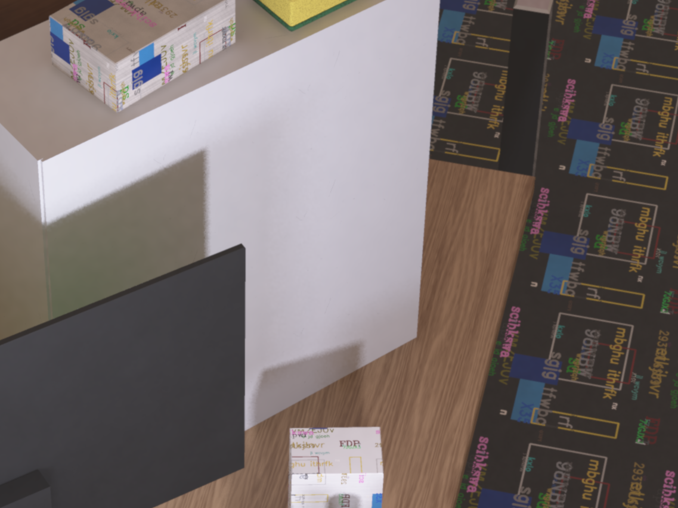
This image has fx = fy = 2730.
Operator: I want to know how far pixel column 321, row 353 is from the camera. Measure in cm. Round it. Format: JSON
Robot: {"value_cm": 309}
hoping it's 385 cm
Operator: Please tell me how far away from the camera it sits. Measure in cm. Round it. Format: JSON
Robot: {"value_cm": 309}
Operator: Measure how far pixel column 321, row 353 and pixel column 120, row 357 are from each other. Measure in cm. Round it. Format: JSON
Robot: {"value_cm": 50}
